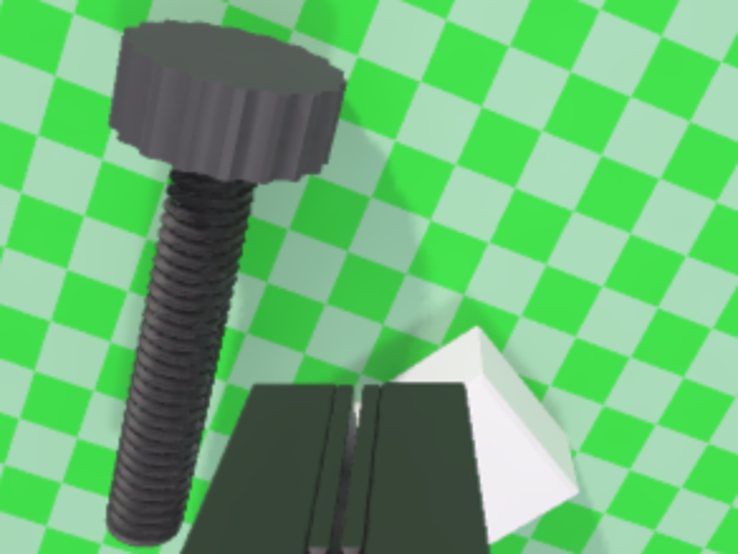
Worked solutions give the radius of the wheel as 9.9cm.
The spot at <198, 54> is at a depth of 19cm.
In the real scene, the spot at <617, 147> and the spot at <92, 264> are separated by 13.9cm, point to point.
